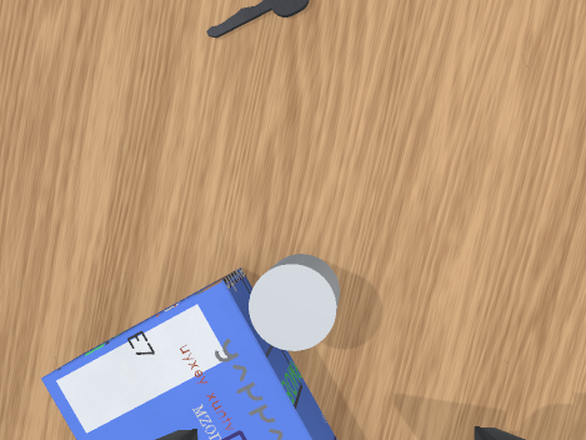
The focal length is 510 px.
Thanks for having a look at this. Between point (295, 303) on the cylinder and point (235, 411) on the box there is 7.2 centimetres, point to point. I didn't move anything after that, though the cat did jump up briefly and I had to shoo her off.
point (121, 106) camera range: 33.8 centimetres
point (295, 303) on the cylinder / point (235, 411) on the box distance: 7.2 centimetres
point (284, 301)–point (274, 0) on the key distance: 18.2 centimetres
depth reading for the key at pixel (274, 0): 31.6 centimetres
